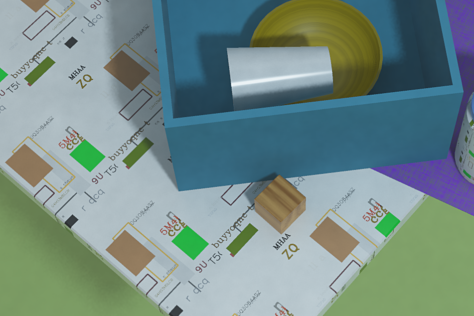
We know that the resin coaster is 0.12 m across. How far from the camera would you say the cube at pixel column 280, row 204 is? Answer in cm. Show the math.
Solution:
True span ≈ 4.8 cm
Edges: (264, 189), (295, 219)
Span in the image = √((295 − 264)² + (219 − 189)²) = 43 px
Focal length ≈ 1350 px
Depth = focal length × true span / span in the image = 1350 × 4.8 / 43 = 150.7 cm
